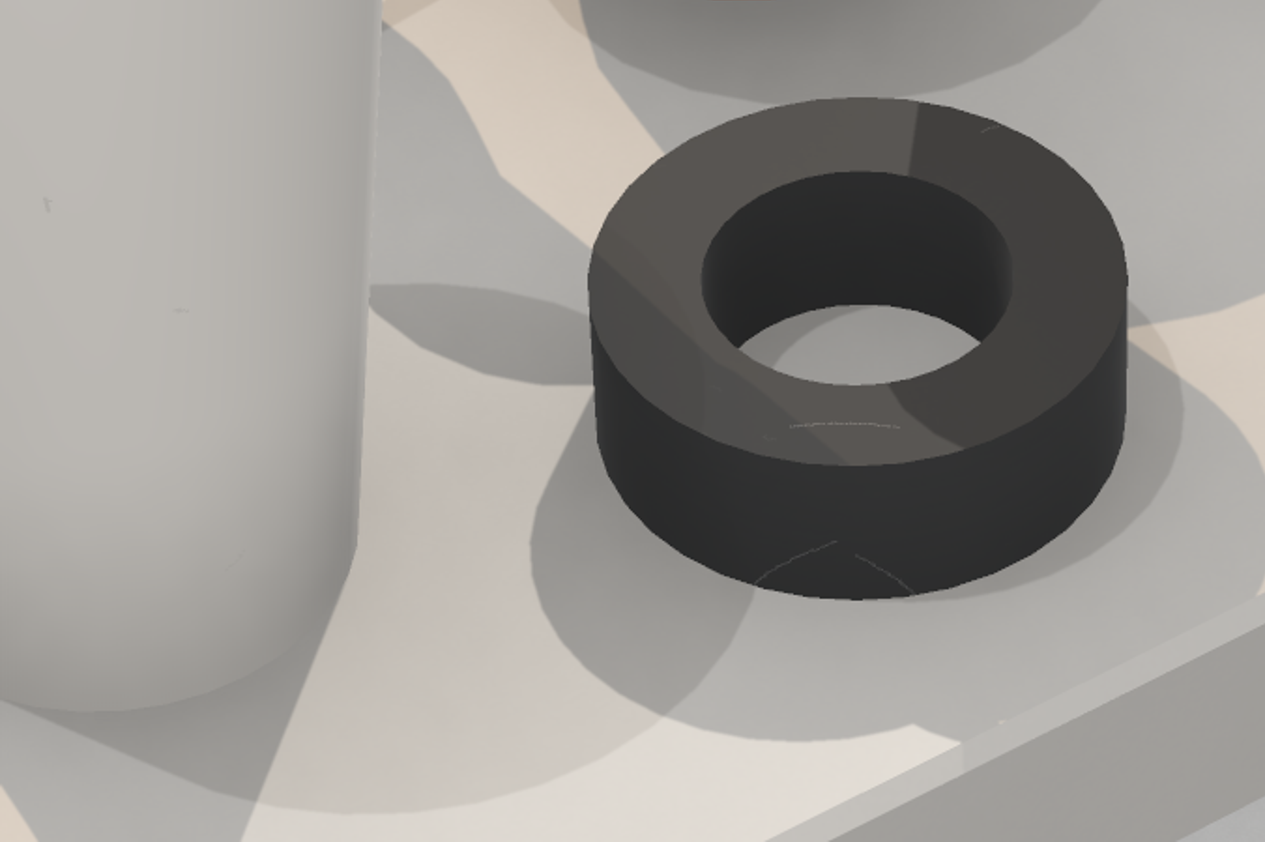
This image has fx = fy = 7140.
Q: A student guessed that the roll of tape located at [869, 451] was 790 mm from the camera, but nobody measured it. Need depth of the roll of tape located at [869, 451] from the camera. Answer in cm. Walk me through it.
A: Real span ≈ 5.4 cm
Endpoints: (592, 348), (1125, 348)
Span in the image = 1125 − 592 = 533 px
Distance from the camera = focal length × real span / span in the image = 7140 × 5.4 / 533 = 72.3 cm
